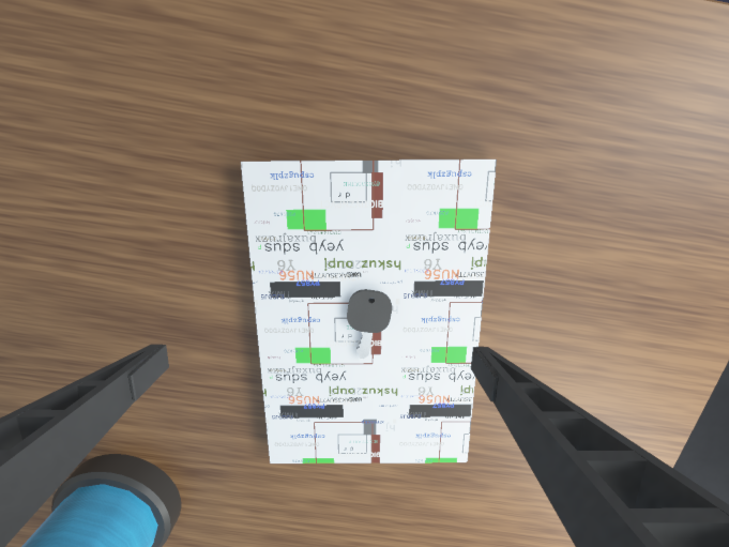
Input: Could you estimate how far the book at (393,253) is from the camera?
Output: ~21.5 centimeters
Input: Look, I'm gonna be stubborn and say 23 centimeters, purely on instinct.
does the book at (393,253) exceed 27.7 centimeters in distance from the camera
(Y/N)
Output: N
